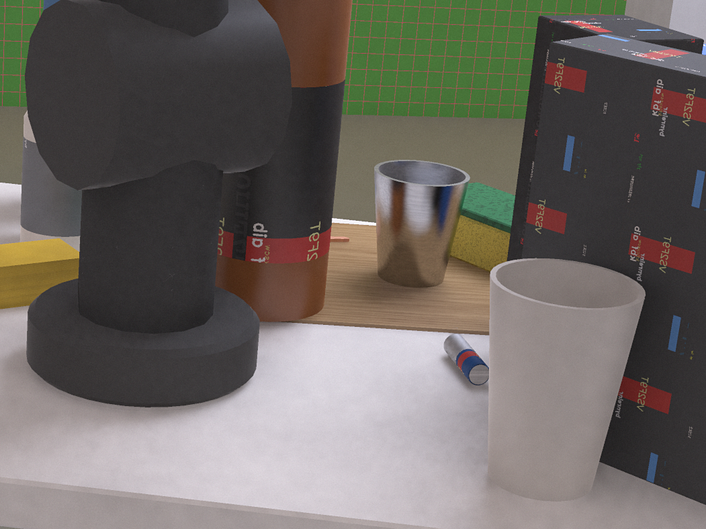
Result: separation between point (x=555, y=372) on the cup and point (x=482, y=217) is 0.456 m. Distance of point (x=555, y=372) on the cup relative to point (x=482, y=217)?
0.456 m
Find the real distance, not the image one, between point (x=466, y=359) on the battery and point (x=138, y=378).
0.25 m
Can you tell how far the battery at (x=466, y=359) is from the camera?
Depth: 1.202 m.
